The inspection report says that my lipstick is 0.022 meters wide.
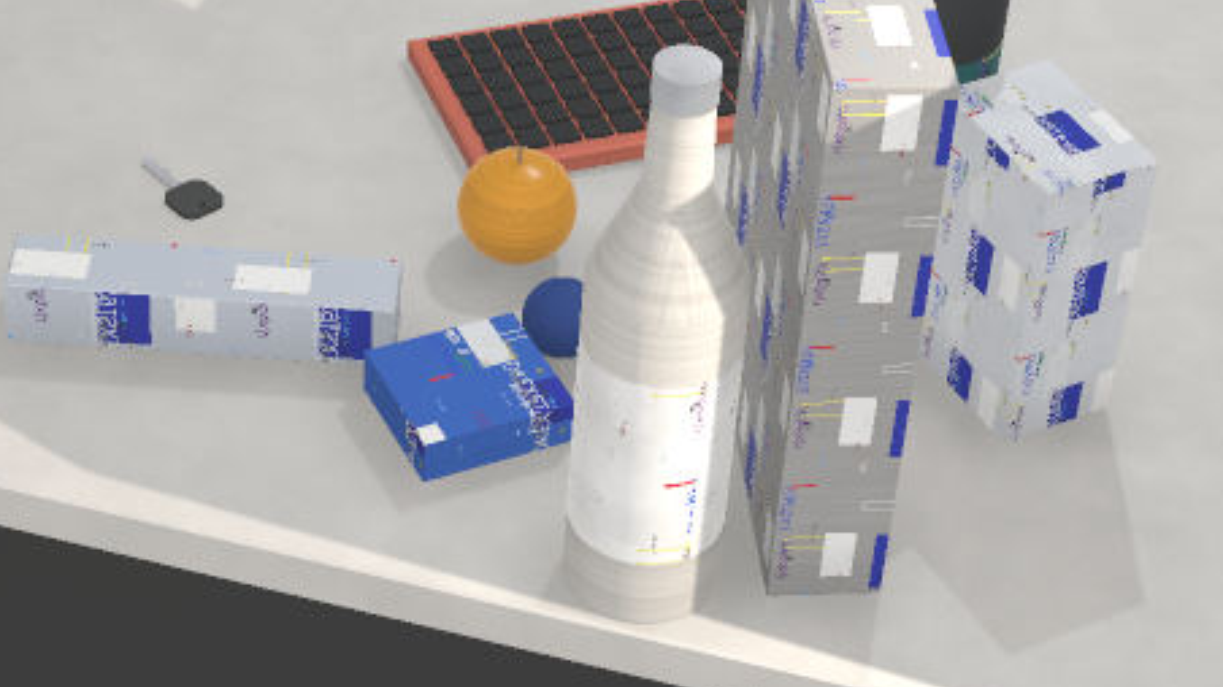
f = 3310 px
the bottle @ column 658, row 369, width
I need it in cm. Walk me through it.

Depth ≈ 148.6 cm
Edges: (581, 326), (742, 344)
Apparent size = √((742 − 581)² + (344 − 326)²) = 162 px
True size = depth × apparent size / focal length = 148.6 × 162 / 3310 = 7.3 cm
